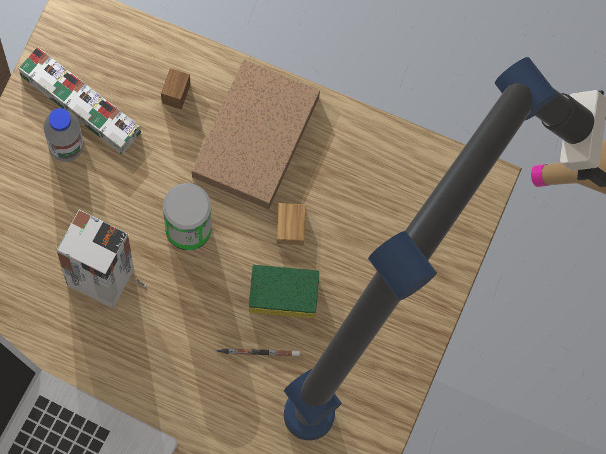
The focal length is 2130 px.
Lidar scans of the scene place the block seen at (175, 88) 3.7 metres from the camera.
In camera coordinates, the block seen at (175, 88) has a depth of 3.7 metres.
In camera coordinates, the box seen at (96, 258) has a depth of 3.4 metres.
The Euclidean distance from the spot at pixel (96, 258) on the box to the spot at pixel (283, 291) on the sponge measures 0.4 metres.
